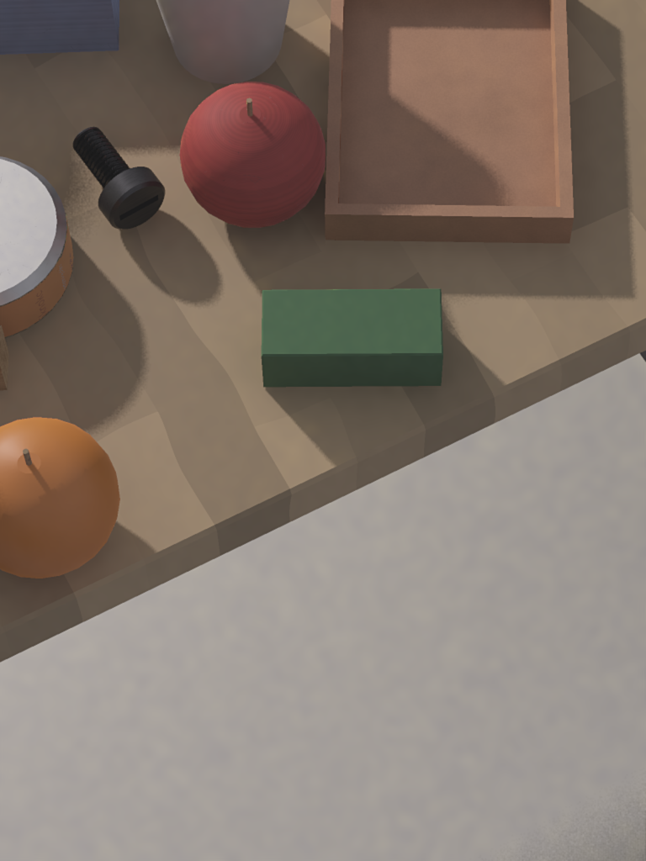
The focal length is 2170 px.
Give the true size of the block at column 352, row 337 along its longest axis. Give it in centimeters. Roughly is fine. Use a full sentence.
Along its longest axis, the block at column 352, row 337 measures 8 cm.
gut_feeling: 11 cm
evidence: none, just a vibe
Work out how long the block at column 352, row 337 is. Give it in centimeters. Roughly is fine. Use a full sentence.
The overall length of the block at column 352, row 337 works out to 8 cm.
